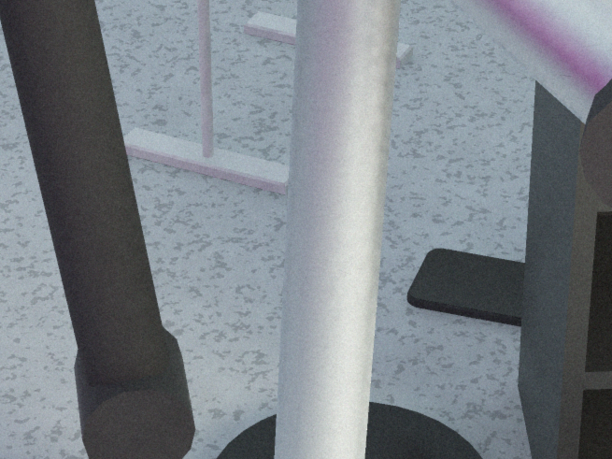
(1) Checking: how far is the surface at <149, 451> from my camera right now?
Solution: 1394 millimetres
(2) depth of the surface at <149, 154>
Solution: 1905 millimetres
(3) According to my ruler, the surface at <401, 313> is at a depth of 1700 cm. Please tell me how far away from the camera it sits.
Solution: Roughly 1722 millimetres. The 1700 cm figure must have the wrong number or unit.
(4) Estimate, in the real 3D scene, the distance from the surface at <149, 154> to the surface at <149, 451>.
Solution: 550 millimetres
